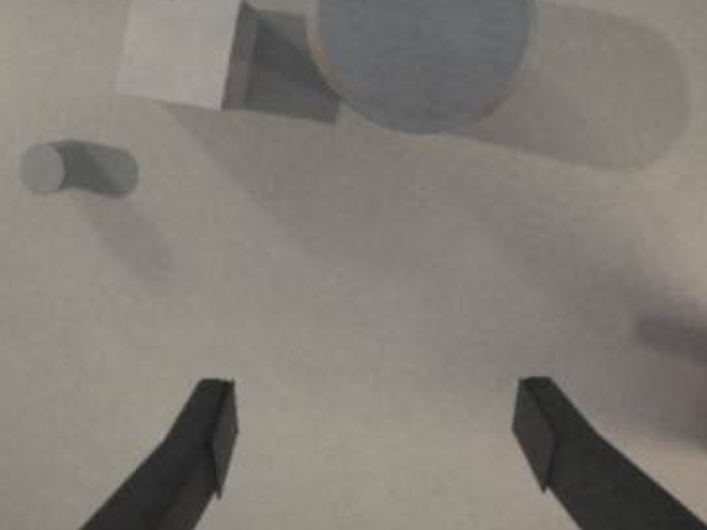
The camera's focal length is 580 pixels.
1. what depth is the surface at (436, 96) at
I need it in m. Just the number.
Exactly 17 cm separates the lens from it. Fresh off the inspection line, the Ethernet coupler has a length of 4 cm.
0.17
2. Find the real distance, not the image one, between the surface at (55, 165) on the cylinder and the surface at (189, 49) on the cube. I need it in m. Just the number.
0.091
